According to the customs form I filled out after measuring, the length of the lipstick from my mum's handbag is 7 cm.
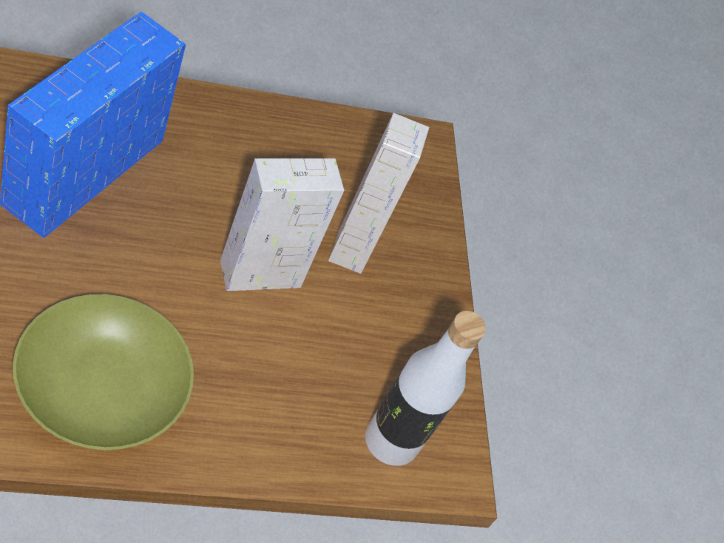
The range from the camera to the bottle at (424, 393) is 115 cm.
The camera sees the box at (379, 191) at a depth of 127 cm.
